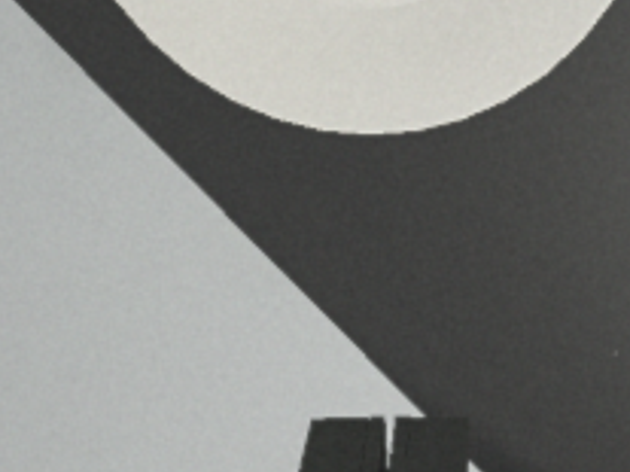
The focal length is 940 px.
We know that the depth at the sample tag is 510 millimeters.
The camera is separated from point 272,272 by 1381 millimeters.
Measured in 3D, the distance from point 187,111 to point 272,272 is 973 millimeters.
